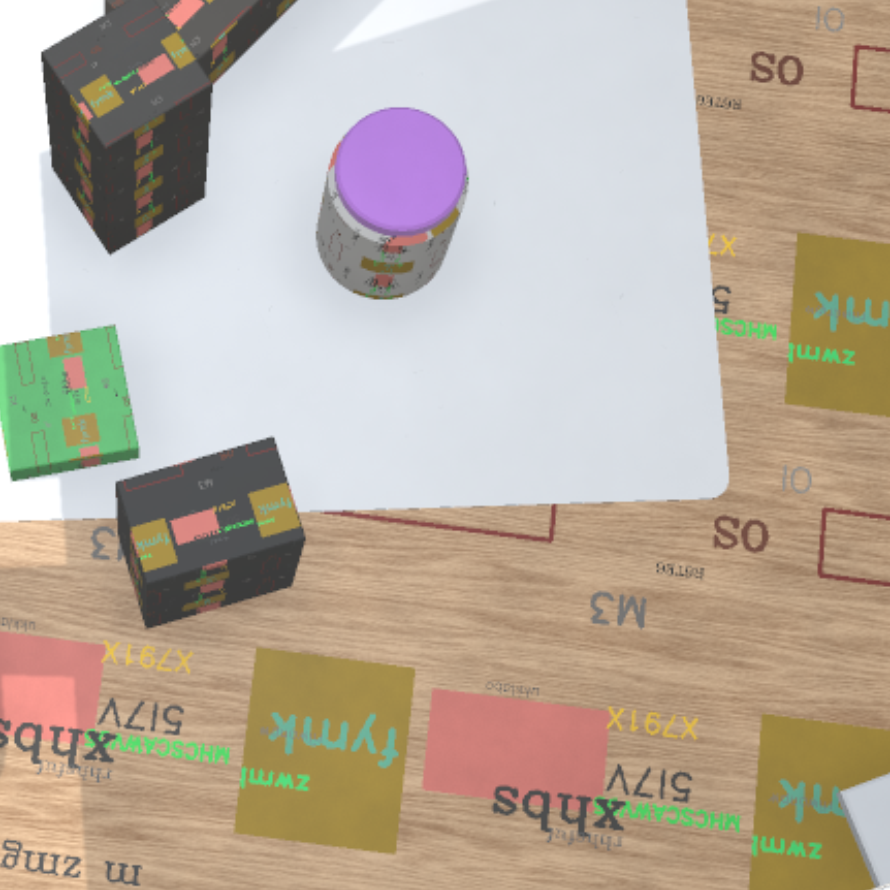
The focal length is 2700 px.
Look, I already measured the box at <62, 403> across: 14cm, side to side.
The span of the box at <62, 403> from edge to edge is 14cm.
